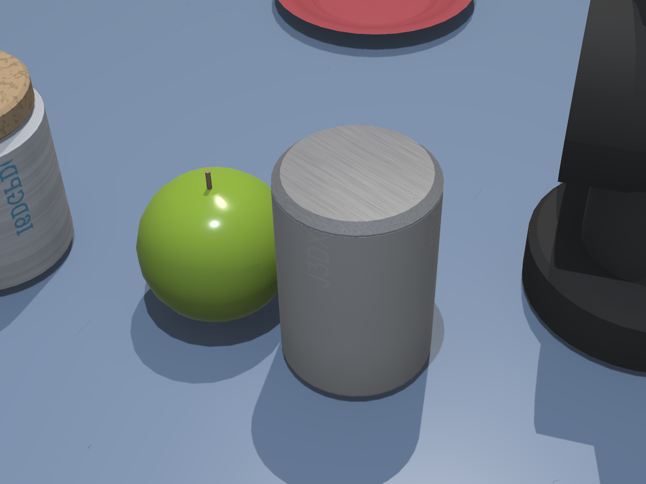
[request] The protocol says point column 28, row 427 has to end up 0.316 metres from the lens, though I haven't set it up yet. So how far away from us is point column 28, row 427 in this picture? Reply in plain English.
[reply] Point column 28, row 427 sits about 0.471 metres away.
